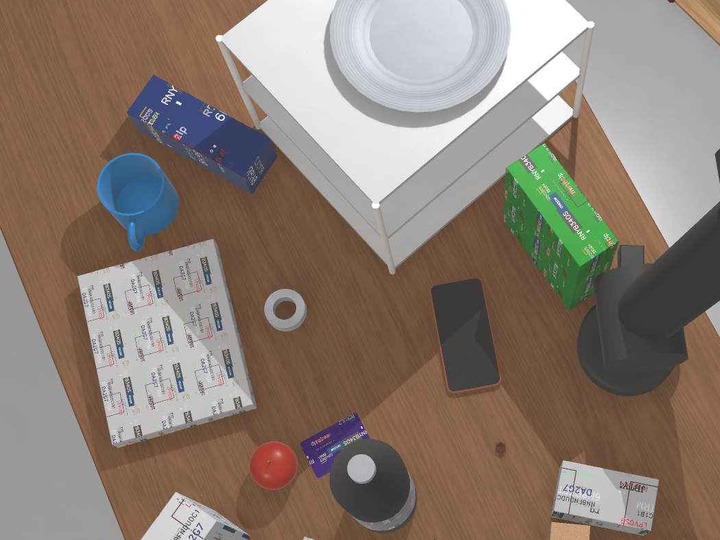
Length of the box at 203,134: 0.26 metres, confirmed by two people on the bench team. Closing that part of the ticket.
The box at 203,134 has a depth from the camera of 2.15 metres.
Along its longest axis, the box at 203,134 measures 0.26 metres.
